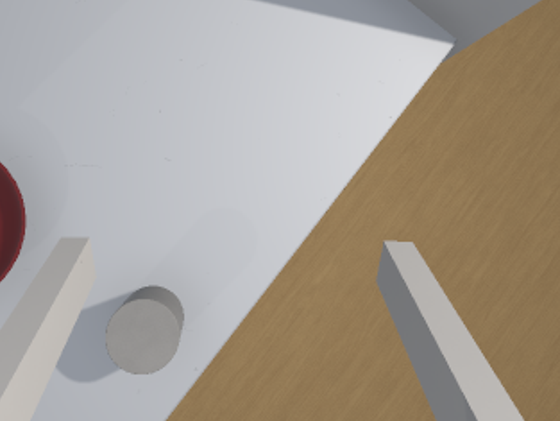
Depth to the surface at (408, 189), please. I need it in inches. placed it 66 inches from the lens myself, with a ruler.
66 inches.
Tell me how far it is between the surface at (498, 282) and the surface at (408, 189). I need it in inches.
~18.9 inches.
